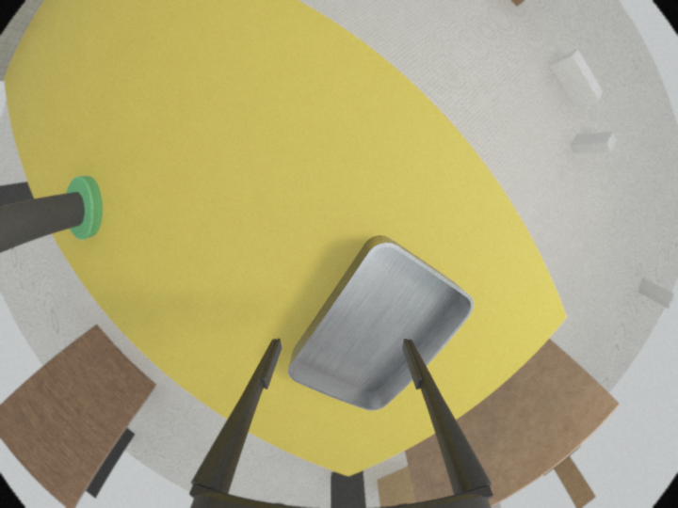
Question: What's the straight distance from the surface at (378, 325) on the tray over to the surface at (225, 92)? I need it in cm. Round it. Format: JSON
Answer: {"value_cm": 30}

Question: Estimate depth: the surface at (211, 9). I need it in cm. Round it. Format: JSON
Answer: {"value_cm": 16}

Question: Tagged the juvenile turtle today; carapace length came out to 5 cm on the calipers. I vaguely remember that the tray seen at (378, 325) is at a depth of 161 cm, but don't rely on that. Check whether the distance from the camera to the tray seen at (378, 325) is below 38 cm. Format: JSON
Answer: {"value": true}

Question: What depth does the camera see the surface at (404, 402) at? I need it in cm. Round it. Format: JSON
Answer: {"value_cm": 30}

